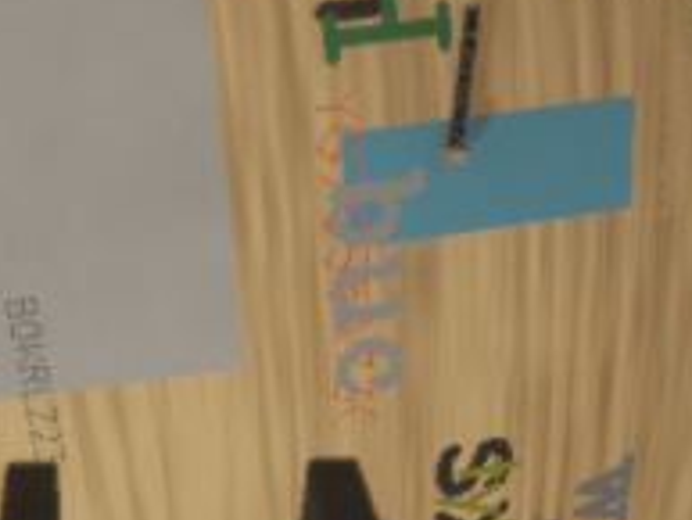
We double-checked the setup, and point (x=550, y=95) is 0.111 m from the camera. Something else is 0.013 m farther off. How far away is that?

0.124 m

